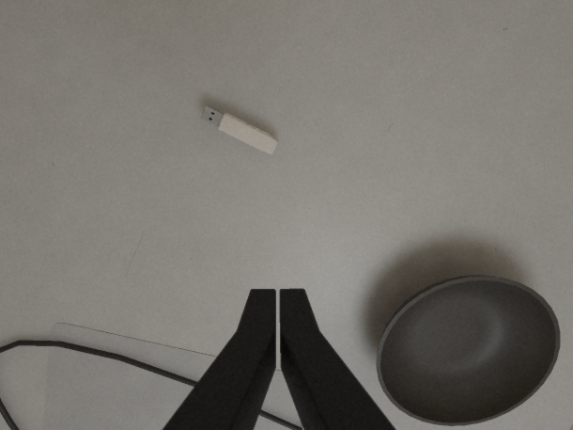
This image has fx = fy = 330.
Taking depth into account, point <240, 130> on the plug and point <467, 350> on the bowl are 23.5 cm apart.
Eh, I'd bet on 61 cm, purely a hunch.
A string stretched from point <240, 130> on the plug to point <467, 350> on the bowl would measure 23.5 cm.
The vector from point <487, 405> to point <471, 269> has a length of 10.4 cm.
